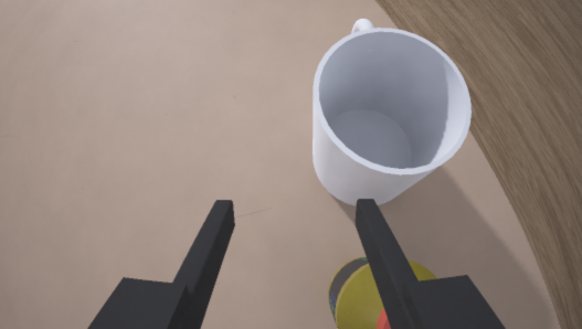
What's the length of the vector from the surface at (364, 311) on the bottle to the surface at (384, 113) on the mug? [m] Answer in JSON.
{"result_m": 0.185}
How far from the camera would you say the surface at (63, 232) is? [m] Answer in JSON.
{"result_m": 0.273}
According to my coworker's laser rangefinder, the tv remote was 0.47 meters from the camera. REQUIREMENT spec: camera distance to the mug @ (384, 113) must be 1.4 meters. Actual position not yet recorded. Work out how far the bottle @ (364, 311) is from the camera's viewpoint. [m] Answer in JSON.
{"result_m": 0.142}
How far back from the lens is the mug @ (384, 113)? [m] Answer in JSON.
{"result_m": 0.277}
